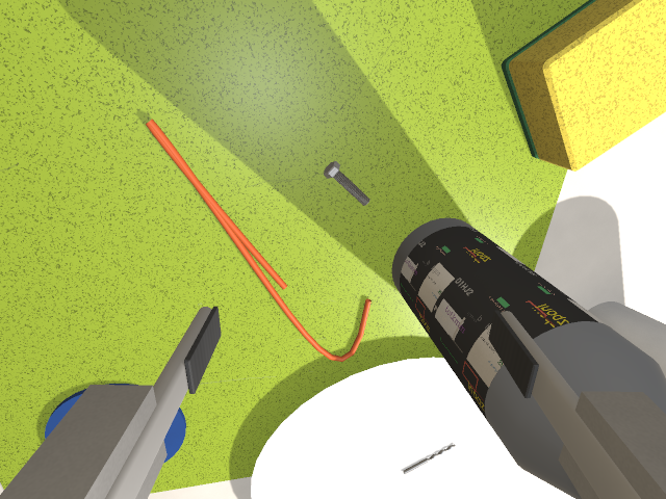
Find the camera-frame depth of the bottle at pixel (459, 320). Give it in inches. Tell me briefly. 7.6 inches or so.
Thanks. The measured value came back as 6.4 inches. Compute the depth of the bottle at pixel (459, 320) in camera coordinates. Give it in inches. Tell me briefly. From what you told me, 6.4 inches.
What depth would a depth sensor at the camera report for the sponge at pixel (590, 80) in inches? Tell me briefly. The depth is 6.7 inches.
